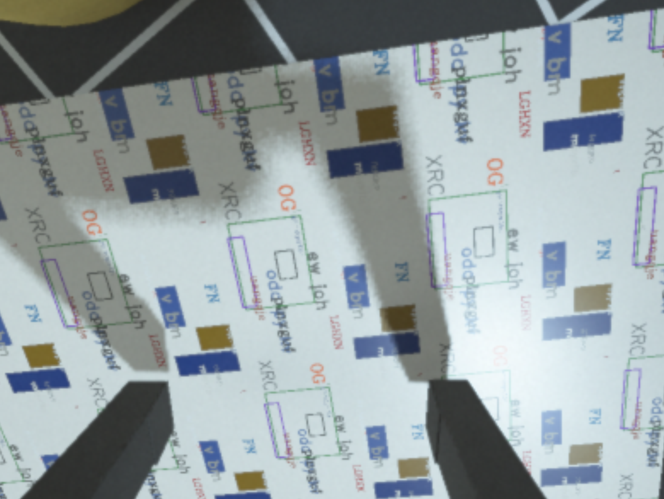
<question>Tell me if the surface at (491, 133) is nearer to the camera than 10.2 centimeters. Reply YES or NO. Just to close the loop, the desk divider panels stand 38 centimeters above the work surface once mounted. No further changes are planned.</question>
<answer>NO</answer>
